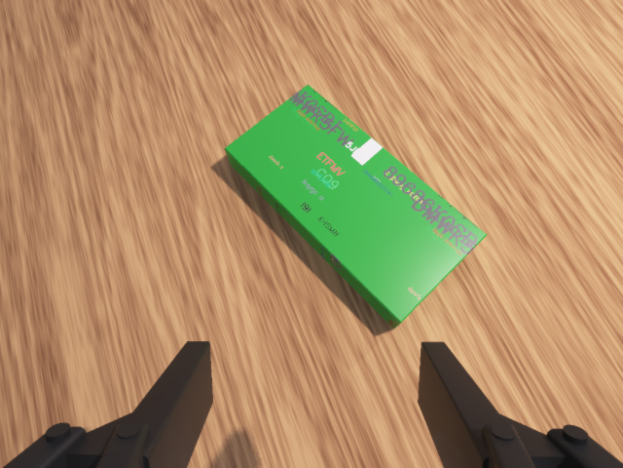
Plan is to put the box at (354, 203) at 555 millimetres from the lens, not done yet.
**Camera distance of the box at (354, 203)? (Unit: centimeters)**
27.7 cm

